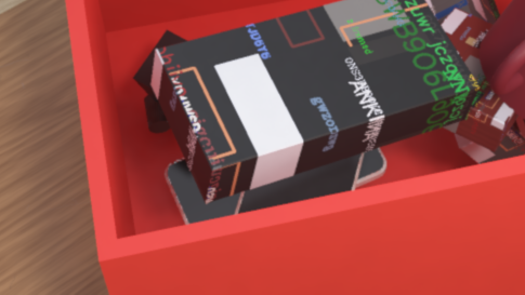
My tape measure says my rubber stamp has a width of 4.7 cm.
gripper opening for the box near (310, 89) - 9.1 cm
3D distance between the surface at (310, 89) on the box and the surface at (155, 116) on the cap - 22.4 cm
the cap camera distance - 91.1 cm
